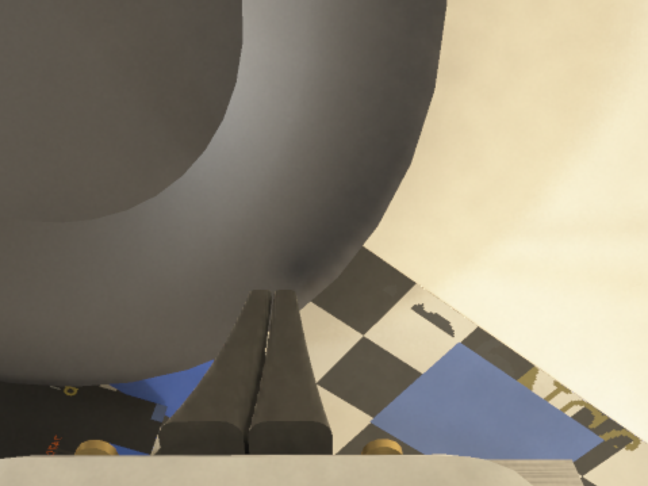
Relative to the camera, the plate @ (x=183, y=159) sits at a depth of 127 millimeters.
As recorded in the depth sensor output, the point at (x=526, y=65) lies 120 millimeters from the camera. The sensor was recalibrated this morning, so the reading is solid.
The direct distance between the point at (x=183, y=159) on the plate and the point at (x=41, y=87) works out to 31 millimeters.
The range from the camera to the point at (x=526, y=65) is 120 millimeters.
